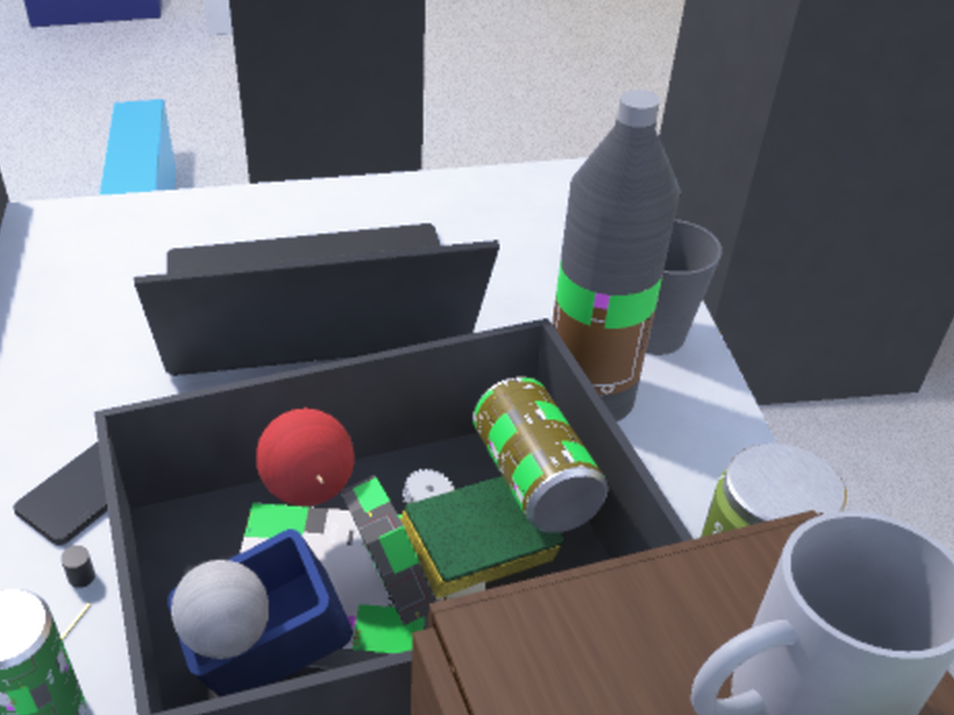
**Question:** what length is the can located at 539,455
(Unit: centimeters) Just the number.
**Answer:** 13.2

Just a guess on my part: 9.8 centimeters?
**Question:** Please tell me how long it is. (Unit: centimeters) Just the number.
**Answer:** 13.2

